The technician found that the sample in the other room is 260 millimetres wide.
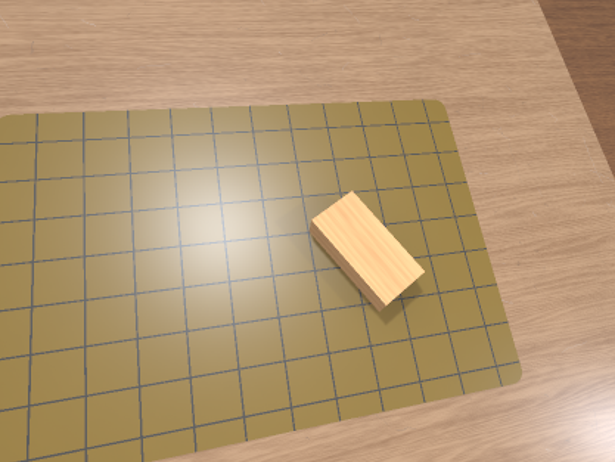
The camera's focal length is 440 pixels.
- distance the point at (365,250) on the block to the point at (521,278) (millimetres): 143
